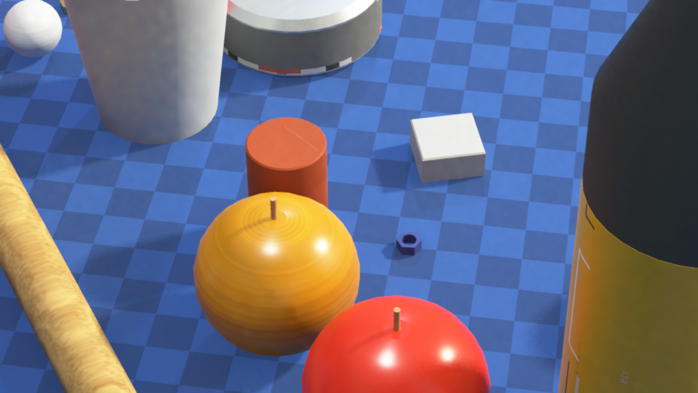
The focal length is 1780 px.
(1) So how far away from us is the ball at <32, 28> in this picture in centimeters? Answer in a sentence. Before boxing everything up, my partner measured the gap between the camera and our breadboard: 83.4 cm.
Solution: It's about 85.6 cm away.
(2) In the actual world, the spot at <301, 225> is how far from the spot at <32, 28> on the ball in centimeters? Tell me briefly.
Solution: About 22.7 cm apart.
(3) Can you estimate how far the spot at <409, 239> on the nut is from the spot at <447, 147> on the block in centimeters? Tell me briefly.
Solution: Estimated: 5.2 cm.
